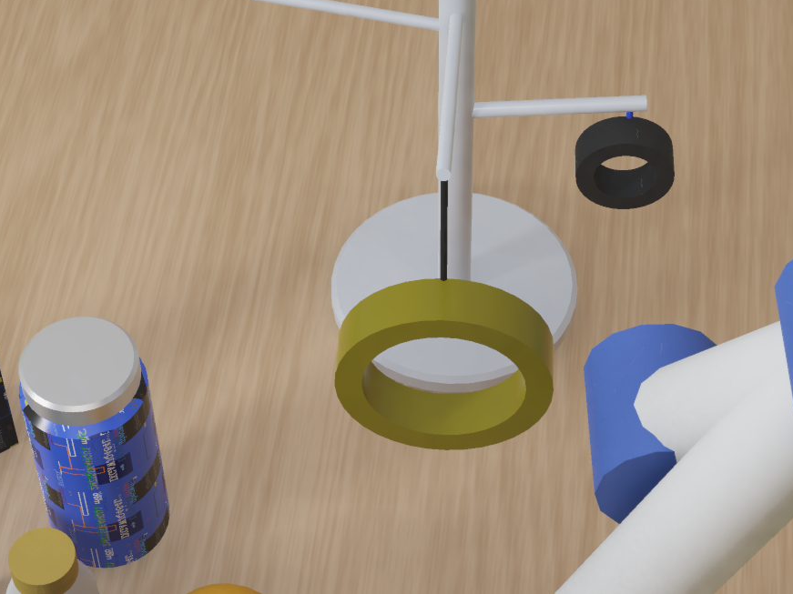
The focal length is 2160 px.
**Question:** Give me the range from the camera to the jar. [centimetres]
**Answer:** 100

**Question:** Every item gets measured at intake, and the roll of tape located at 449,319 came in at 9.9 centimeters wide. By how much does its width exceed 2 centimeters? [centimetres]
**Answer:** 7.9

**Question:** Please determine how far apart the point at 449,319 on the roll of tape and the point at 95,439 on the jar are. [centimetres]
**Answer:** 17.9

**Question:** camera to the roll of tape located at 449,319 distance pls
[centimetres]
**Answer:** 95.9

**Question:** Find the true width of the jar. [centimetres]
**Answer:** 5.9

